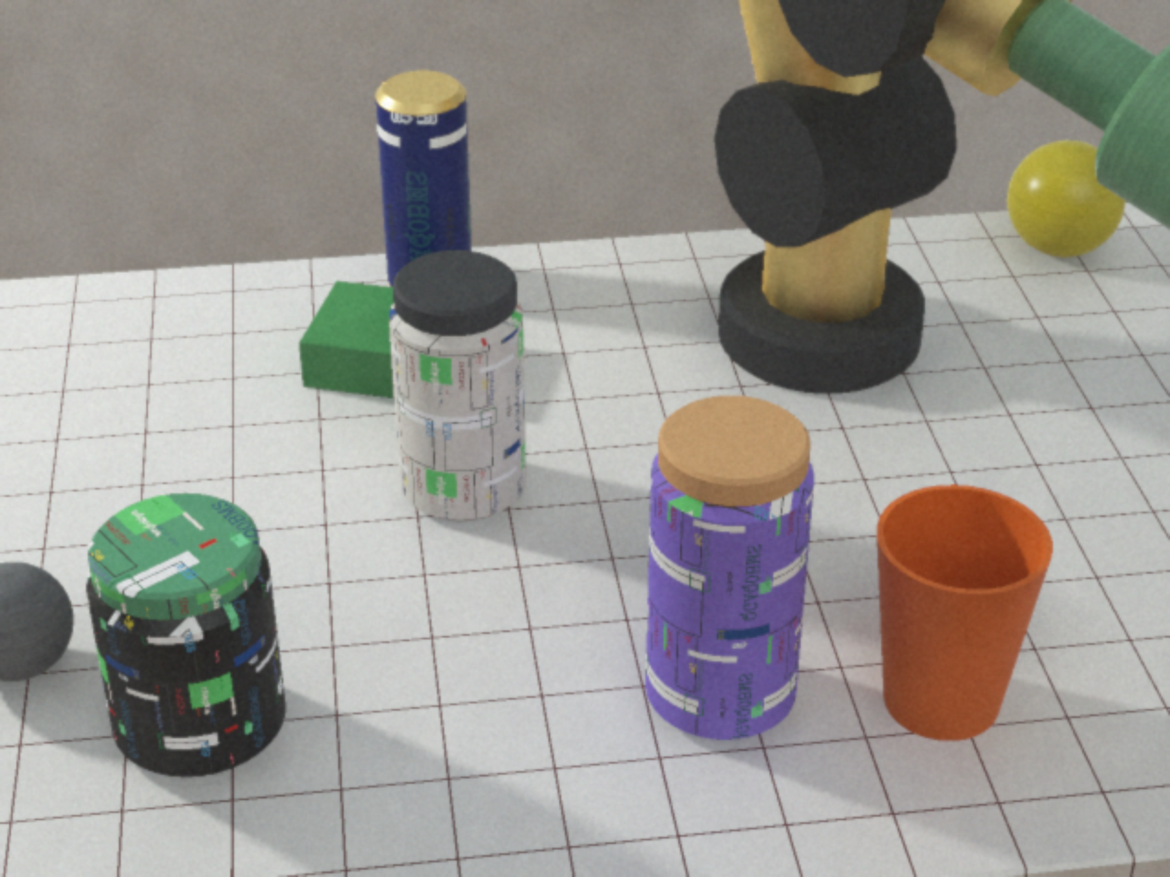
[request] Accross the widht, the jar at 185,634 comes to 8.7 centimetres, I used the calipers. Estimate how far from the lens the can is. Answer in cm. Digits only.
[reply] 134.2
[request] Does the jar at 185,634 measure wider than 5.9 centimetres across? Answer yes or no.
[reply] yes
